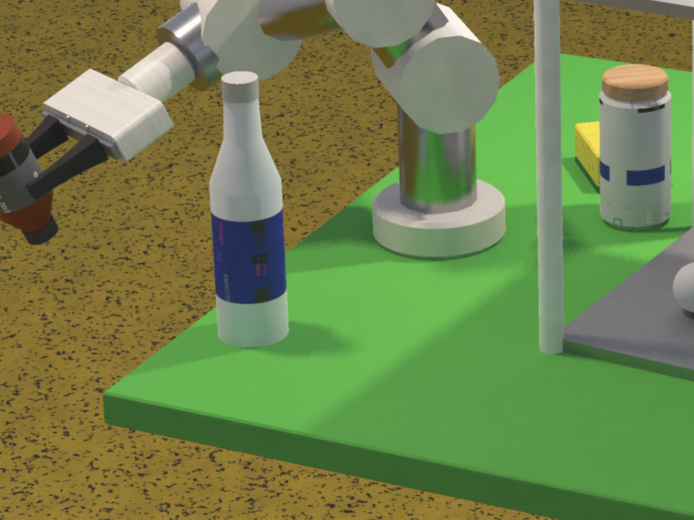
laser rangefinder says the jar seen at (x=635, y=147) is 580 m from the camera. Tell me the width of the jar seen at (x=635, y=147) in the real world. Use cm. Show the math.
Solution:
580 m can't be right, so I'll go by the picture.
Depth ≈ 275.4 cm
Opposite edges: (600, 147), (670, 147)
Size in pixels = 670 - 600 = 70 px
Focal length ≈ 3060 px
Actual size = depth × size in pixels / focal length = 275.4 × 70 / 3060 = 6.3 cm
